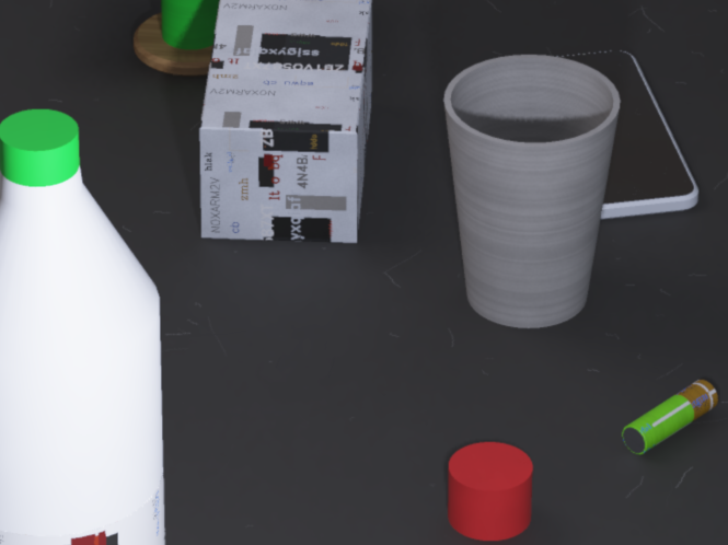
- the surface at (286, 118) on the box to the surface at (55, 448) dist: 1.6 ft.
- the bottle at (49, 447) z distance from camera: 6.4 ft.
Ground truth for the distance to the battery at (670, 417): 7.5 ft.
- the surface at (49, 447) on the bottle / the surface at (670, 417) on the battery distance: 1.4 ft.
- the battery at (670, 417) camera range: 7.5 ft.
